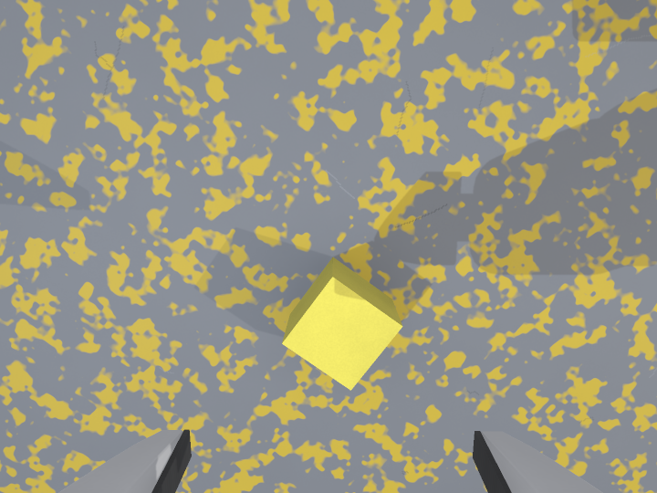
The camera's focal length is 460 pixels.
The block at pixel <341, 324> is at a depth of 18.3 cm.
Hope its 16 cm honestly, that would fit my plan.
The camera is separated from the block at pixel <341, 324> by 18.3 cm.
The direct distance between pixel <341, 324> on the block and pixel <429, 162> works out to 8.1 cm.
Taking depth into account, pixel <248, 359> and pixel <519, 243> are 13.9 cm apart.
